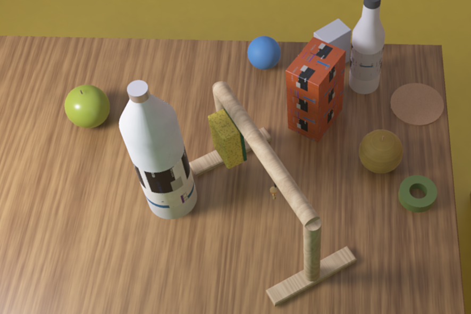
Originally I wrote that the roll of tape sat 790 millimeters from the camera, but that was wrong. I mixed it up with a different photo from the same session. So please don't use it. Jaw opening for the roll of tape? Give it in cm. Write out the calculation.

Depth ≈ 124.7 cm
Edges: (398, 193), (436, 193)
Size in the image = 436 - 398 = 38 px
Focal length ≈ 700 px
Real size = depth * size in the image / focal length = 124.7 * 38 / 700 = 6.8 cm
